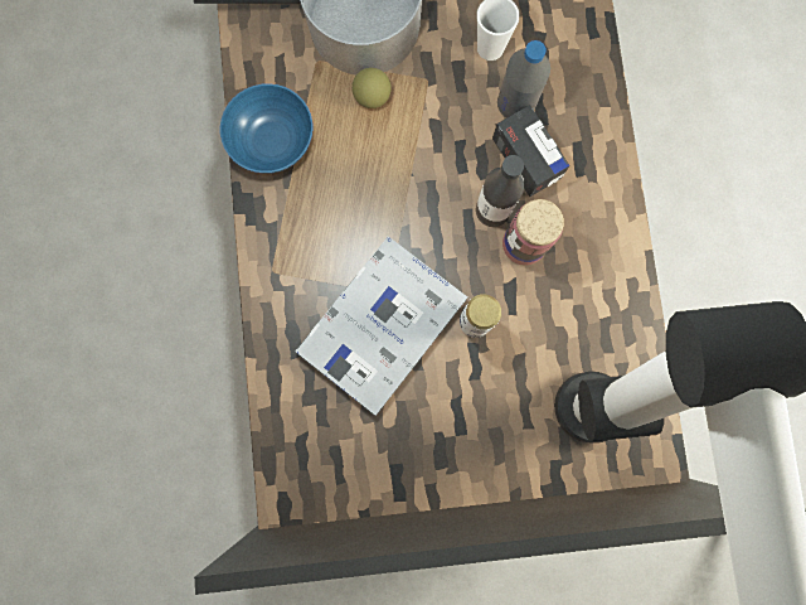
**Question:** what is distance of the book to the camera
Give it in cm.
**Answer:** ~118.2 centimetres.

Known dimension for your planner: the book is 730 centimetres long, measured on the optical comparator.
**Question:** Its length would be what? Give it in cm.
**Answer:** It looks closer to 24.1 centimetres, so I'd double-check that 730 centimetres.

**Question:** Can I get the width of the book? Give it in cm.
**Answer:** ~16.5 centimetres.

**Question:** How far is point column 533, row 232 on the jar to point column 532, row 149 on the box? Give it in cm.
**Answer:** ~18.1 centimetres.

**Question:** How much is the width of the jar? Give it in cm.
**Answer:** ~7.3 centimetres.

